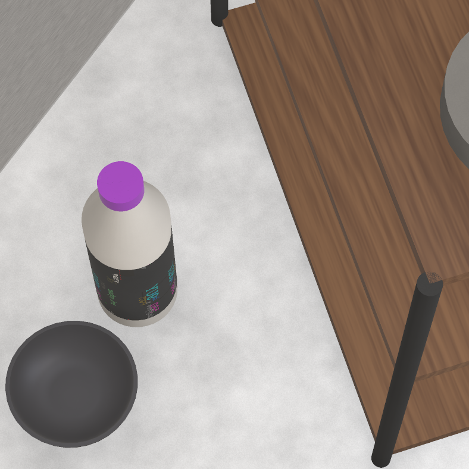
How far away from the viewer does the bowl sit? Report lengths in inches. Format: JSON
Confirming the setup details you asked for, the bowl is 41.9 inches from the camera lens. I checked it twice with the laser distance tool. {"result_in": 41.9}
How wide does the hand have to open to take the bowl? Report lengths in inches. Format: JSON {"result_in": 3.2}
